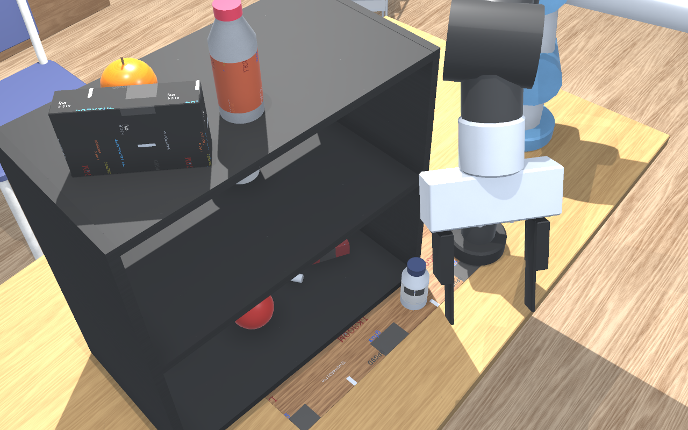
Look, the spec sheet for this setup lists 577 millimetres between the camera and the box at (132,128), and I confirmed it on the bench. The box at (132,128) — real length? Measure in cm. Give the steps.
Depth = 57.7 cm, as given
Edges: (56, 134), (208, 122)
Span in the image = sqrt((208 - 56)^2 + (134 - 122)^2) = 152 px
Focal length ≈ 730 px
Actual span = depth * span in the image / focal length = 57.7 * 152 / 730 = 12.0 cm
